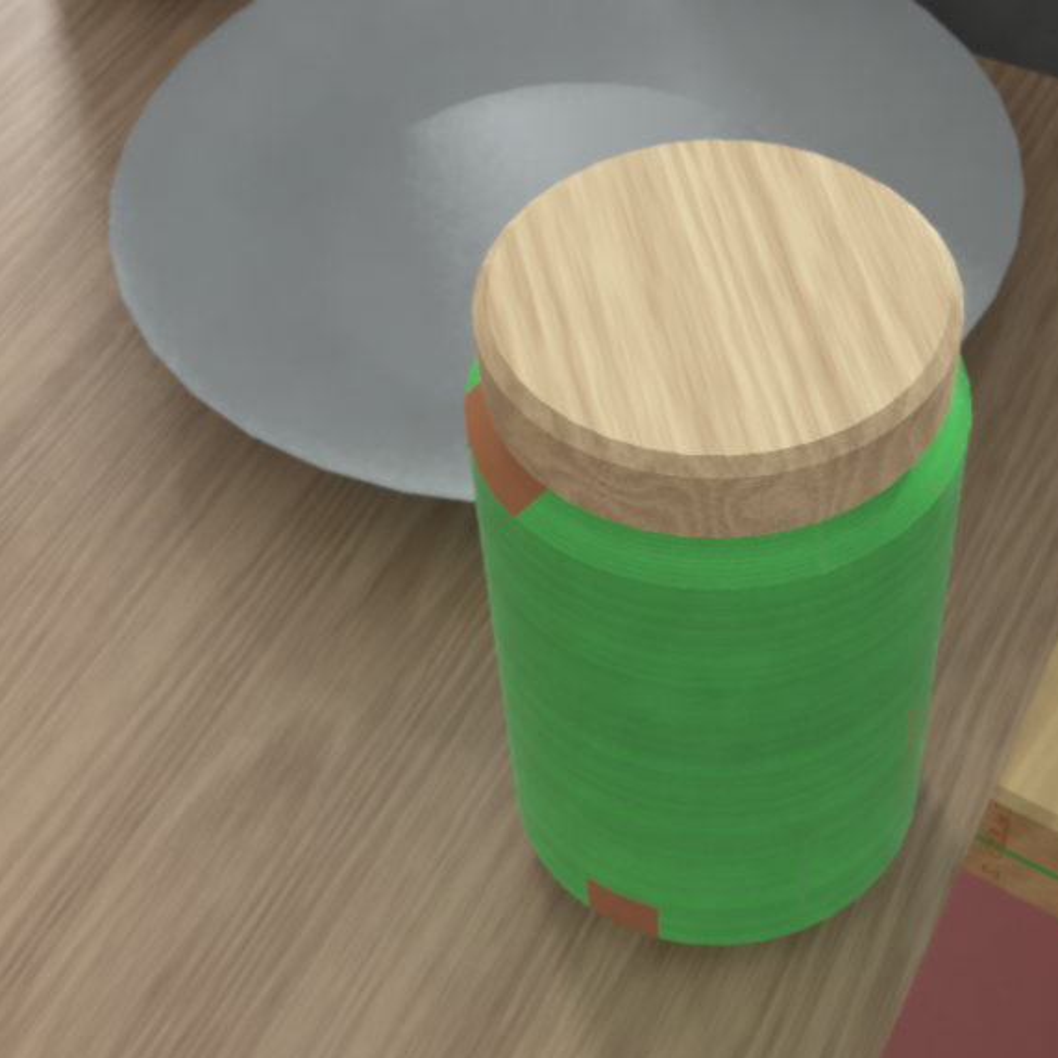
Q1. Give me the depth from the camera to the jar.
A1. About 25.3 centimeters from the camera.

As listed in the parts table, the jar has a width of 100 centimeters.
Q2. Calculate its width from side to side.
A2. About 6.5 centimeters, going by the photo. Is 100 centimeters a typo?

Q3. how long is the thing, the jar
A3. I make the jar about 12.8 centimeters.

